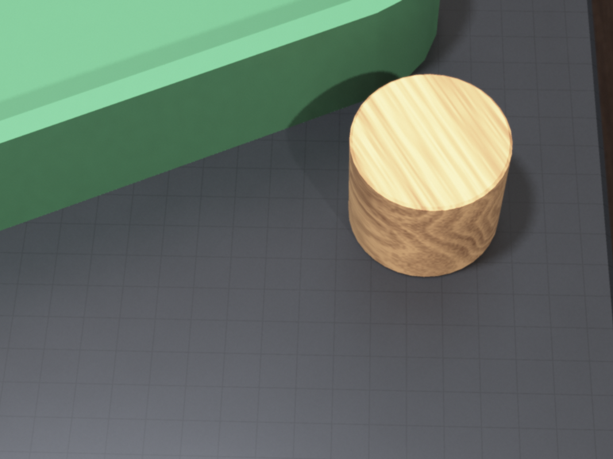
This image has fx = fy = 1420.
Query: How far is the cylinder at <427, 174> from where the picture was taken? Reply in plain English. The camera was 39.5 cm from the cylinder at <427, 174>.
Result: Based on your figure, 39.5 cm.
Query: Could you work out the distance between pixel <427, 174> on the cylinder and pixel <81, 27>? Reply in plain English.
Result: It comes to 14.1 cm.
